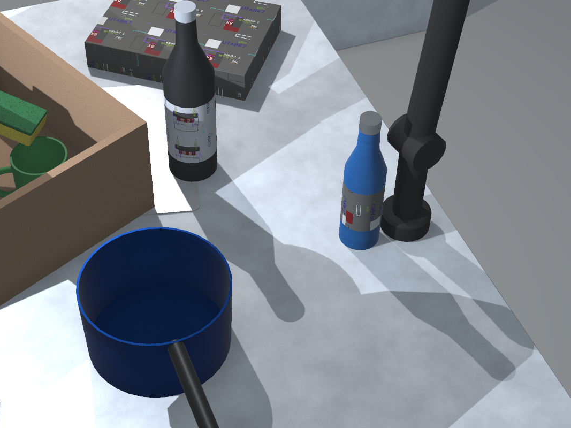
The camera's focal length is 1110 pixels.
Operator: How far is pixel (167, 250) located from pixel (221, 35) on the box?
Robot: 1.7ft
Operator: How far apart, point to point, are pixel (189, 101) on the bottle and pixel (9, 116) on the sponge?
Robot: 0.9ft
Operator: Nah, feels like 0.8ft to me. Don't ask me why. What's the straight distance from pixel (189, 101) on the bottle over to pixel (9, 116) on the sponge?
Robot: 0.9ft
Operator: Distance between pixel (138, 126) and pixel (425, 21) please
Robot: 6.5ft
